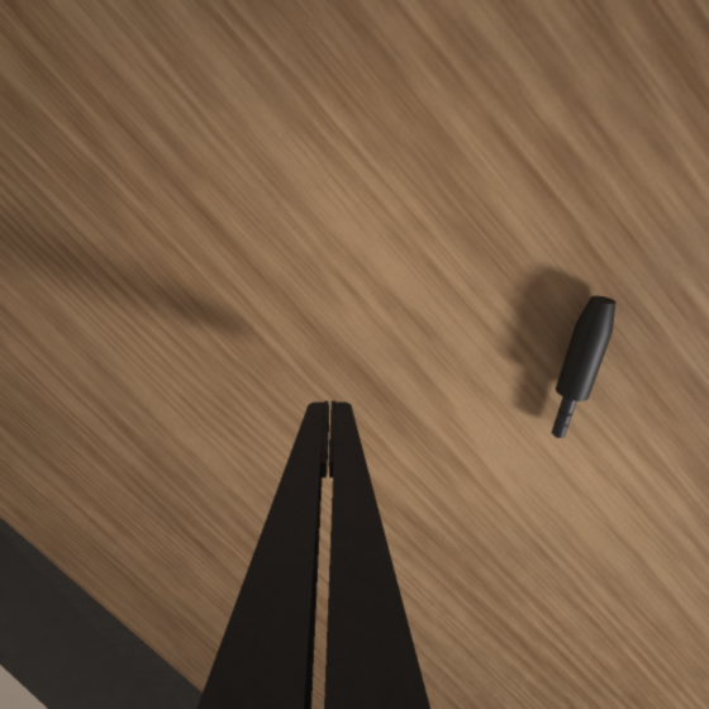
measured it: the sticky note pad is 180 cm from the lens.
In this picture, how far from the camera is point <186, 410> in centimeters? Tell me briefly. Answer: Estimated at 17 cm.
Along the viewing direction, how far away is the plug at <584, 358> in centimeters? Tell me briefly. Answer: About 10 cm from the camera.
